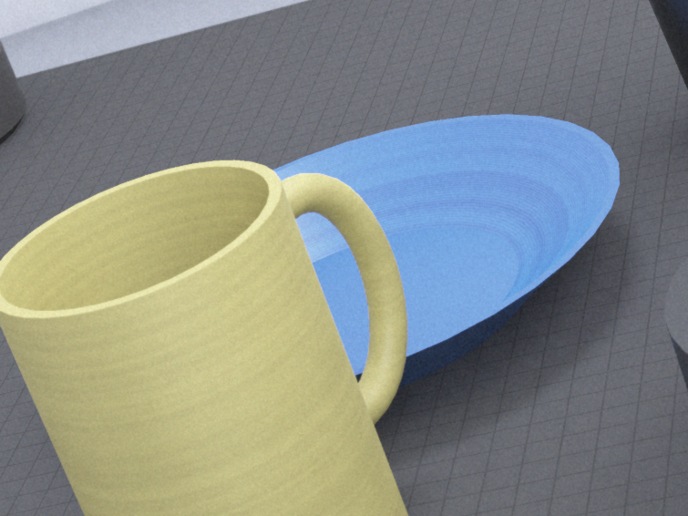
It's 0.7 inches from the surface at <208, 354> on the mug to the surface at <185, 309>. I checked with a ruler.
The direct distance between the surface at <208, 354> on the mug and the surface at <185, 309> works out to 0.7 inches.
